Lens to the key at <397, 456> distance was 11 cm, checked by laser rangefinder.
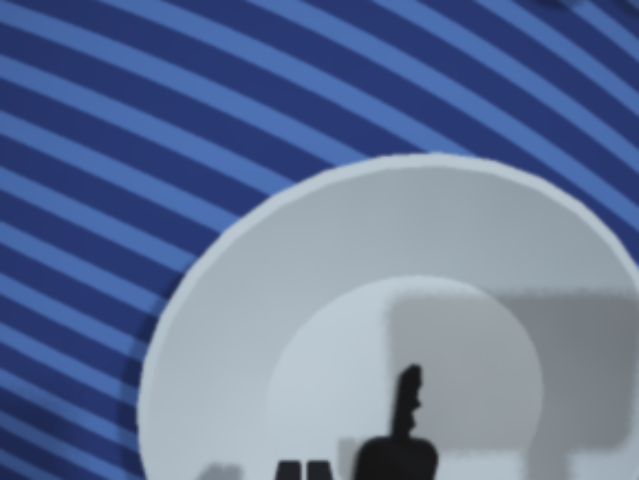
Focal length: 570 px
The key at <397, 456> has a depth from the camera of 11 cm.
